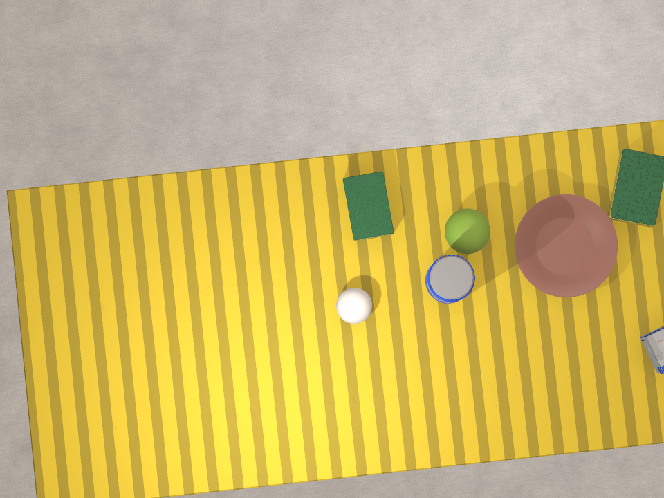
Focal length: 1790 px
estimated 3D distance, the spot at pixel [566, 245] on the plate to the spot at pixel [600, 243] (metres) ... 0.05
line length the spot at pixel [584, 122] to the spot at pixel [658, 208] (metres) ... 0.95
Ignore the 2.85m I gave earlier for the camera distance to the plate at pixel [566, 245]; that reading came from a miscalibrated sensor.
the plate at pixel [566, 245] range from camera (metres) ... 2.83
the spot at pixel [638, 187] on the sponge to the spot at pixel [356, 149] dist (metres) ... 1.03
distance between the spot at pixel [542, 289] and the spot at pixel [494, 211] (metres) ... 0.15
